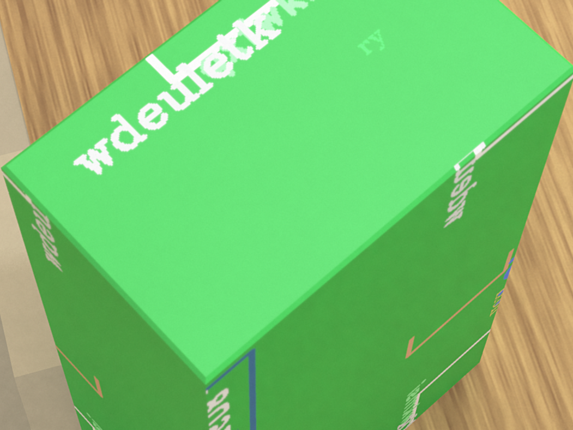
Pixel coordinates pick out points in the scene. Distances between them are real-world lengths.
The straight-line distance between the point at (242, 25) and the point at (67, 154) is 4.2 cm.
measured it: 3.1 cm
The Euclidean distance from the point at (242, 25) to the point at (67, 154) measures 3.1 cm.
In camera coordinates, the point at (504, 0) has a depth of 37.9 cm.
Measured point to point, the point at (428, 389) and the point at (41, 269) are 9.8 cm apart.
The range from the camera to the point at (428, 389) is 32.5 cm.
